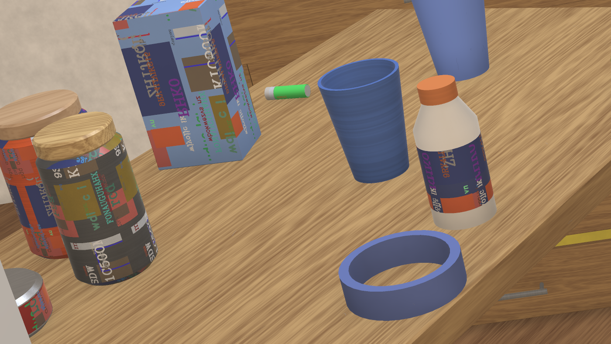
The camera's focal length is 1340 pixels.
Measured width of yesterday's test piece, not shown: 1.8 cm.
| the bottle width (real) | 5.1 cm |
